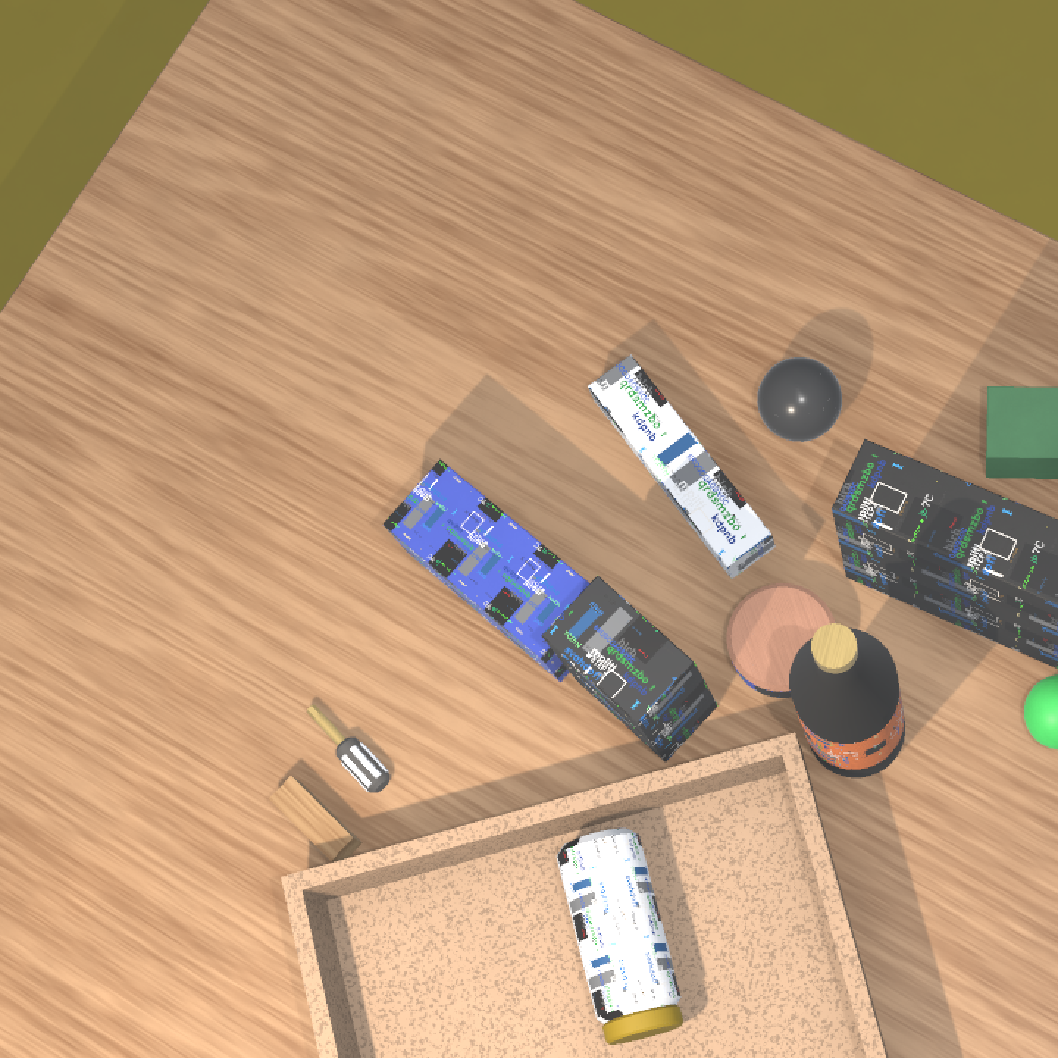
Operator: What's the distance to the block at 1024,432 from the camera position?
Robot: Around 1.86 meters
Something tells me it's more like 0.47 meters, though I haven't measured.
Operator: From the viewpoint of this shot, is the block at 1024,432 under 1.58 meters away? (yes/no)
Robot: No
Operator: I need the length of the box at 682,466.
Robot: Around 0.19 meters
